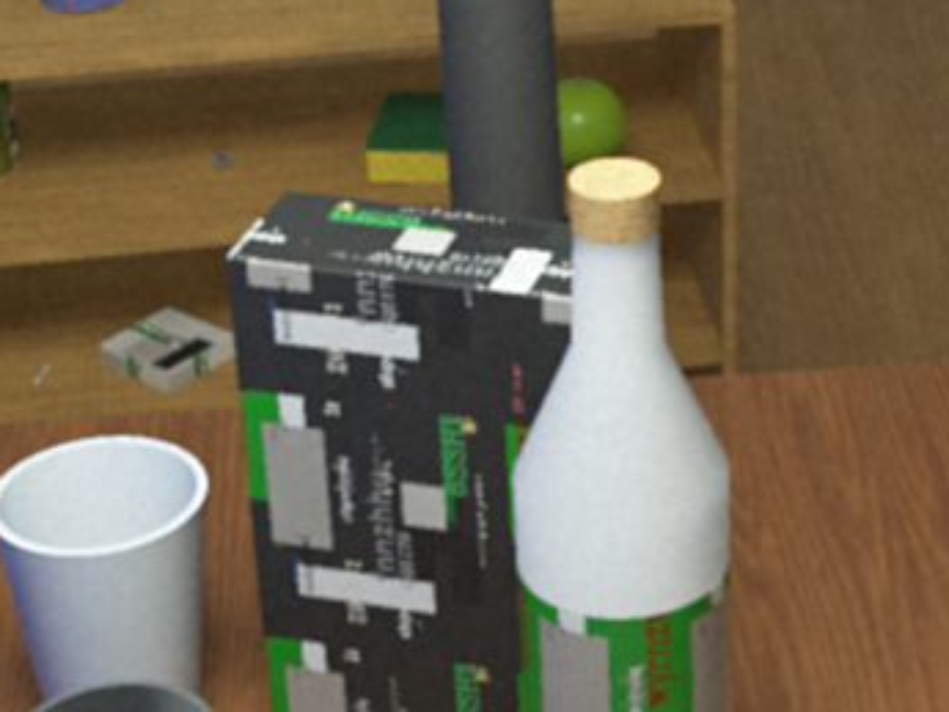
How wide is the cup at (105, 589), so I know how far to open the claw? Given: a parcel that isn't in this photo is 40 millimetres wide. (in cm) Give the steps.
Depth ≈ 104.7 cm
Endpoints: (5, 572), (201, 565)
Size in the image = sqrt((201 - 5)^2 + (572 - 565)^2) = 196 px
Focal length ≈ 2680 px
Real size = depth * size in the image / focal length = 104.7 * 196 / 2680 = 7.7 cm
